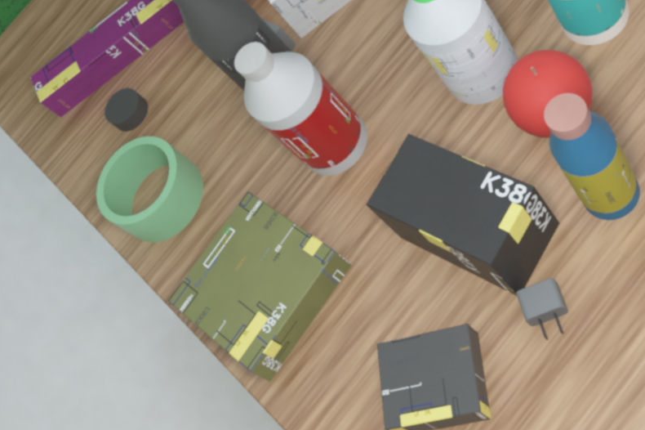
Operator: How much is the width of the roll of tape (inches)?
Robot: 4.1 in
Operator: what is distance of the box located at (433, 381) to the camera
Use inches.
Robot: 30.8 in
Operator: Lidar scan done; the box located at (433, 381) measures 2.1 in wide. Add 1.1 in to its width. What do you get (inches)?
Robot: 3.2 in
